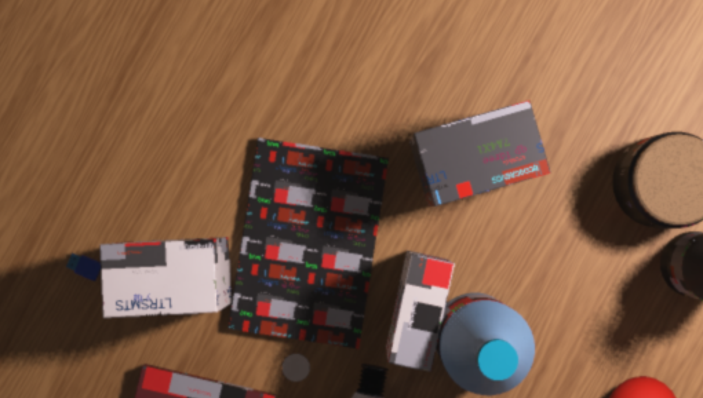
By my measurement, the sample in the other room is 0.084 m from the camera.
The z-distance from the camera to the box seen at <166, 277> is 1.5 m.
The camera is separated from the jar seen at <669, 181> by 1.53 m.
